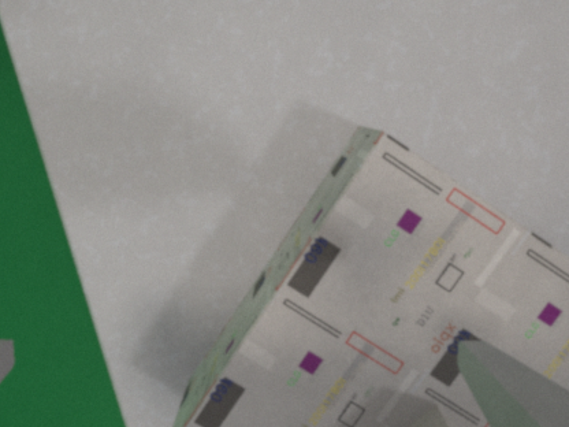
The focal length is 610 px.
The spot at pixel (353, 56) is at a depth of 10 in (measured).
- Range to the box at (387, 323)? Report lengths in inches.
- Depth: 8 in.
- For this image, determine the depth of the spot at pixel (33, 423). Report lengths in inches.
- The depth is 24.8 in.
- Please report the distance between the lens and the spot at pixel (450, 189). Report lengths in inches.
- That's 7.7 in.
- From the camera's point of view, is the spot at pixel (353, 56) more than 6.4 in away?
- yes
